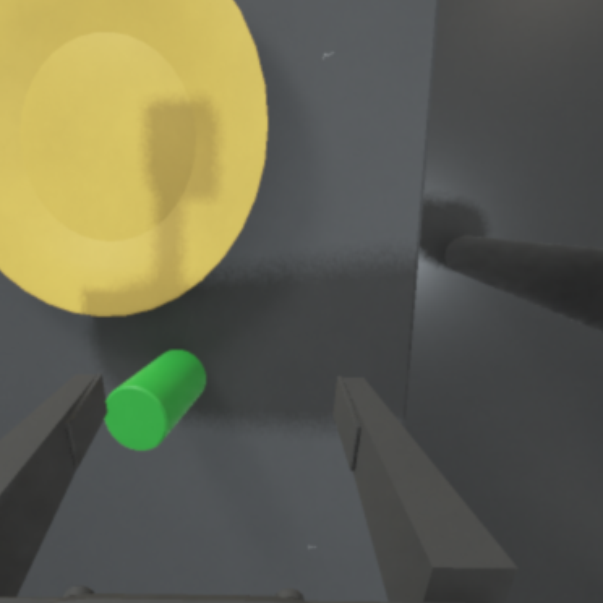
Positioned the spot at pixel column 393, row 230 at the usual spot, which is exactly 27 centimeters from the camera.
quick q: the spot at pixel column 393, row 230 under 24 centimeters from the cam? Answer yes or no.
no
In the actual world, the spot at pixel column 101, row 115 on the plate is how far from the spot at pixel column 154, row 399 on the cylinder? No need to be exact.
21 centimeters
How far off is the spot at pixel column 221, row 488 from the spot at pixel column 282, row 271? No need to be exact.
20 centimeters
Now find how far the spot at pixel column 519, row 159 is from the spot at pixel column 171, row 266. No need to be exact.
113 centimeters
